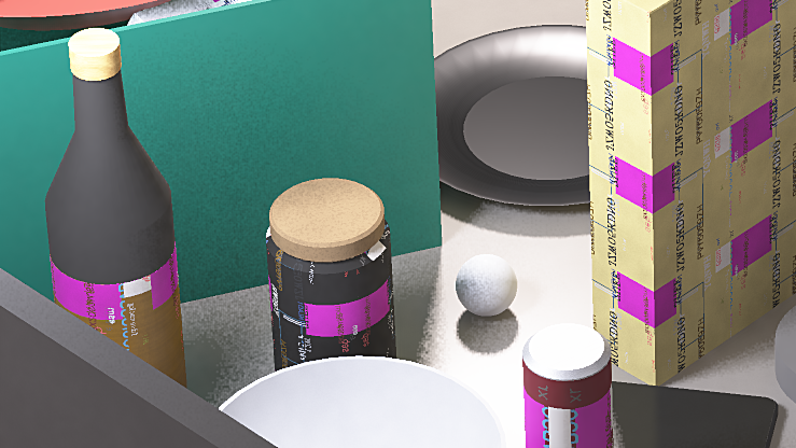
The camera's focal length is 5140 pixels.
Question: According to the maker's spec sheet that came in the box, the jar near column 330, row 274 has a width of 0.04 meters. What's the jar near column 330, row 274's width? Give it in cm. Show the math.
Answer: Actual size ~ 4.0 cm (from the question)
Answer: 4.0 cm
